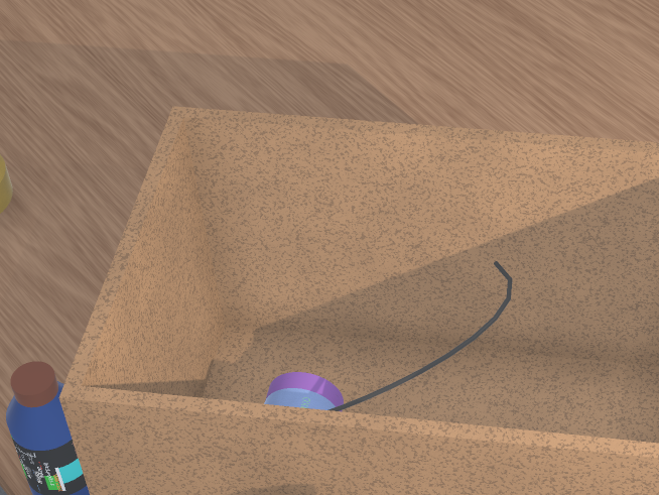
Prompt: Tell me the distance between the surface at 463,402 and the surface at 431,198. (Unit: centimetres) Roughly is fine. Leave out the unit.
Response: 17

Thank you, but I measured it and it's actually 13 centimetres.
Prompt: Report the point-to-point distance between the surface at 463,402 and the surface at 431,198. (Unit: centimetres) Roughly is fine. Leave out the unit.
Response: 13

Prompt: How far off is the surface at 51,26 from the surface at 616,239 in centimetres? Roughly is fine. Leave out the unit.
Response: 51

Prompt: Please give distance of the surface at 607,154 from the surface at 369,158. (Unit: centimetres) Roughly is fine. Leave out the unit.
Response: 13

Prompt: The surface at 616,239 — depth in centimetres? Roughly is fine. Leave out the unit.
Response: 92

